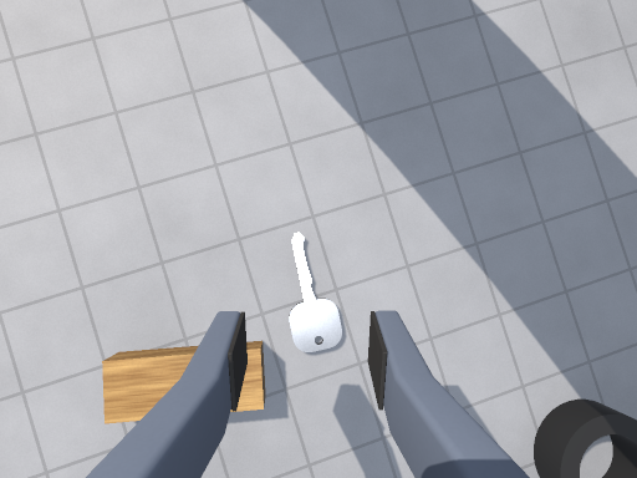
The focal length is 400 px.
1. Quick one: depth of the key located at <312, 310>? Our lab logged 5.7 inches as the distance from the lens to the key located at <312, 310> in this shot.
5.7 inches
